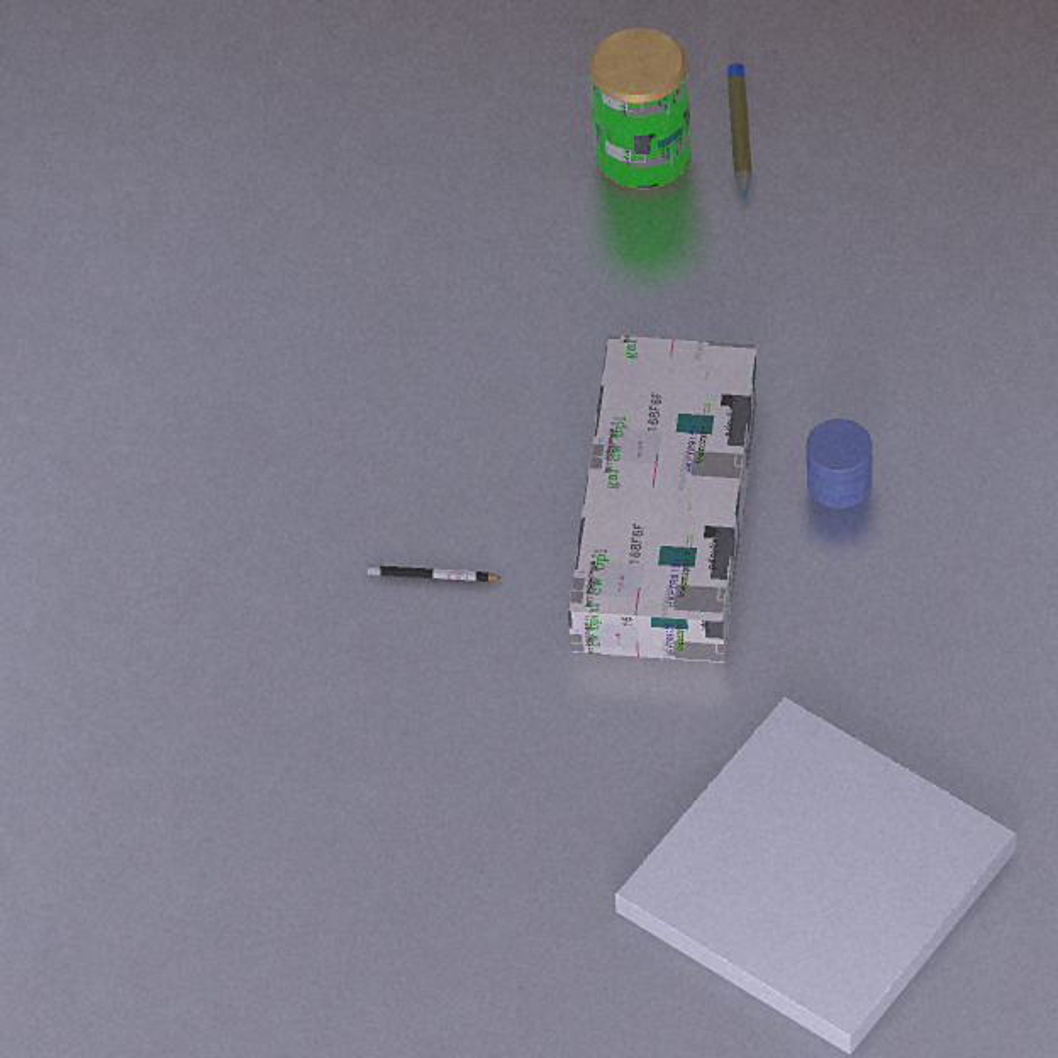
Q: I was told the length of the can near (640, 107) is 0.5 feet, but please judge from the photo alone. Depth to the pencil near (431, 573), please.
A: 12.7 feet
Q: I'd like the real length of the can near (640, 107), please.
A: 0.4 feet
